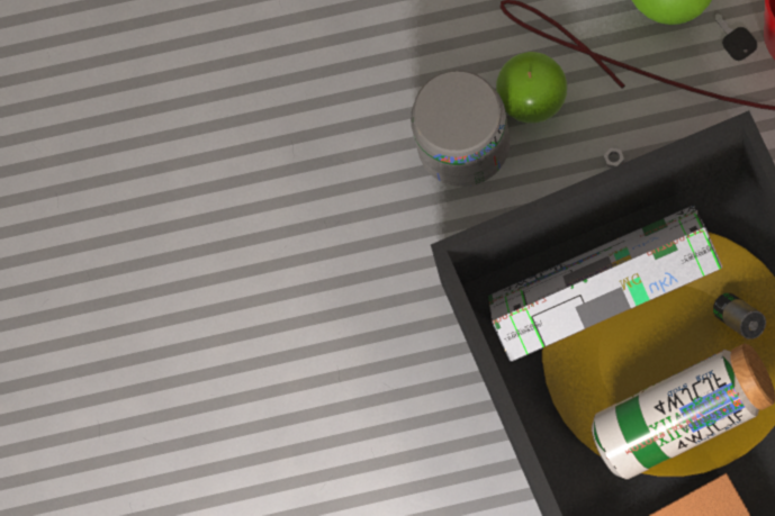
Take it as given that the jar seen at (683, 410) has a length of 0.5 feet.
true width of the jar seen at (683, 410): 0.2 feet
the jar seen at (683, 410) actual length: 0.5 feet
